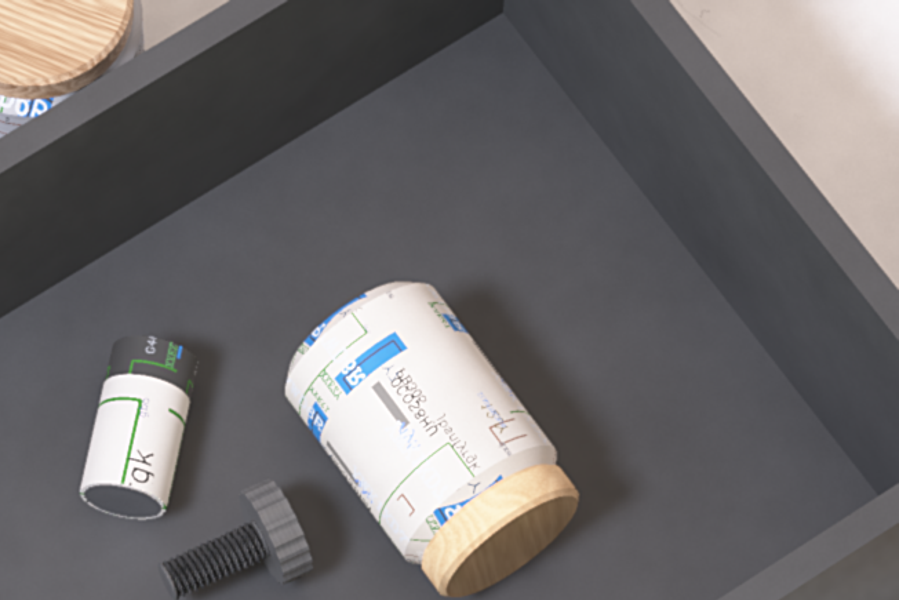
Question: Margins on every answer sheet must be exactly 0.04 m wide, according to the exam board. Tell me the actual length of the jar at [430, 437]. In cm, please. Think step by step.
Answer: Depth ≈ 166.7 cm
Endpoints: (336, 311), (525, 563)
Size in pixels = sqrt((525 - 336)^2 + (563 - 311)^2) = 315 px
Focal length ≈ 4520 px
Physical size = depth * size in pixels / focal length = 166.7 * 315 / 4520 = 11.6 cm
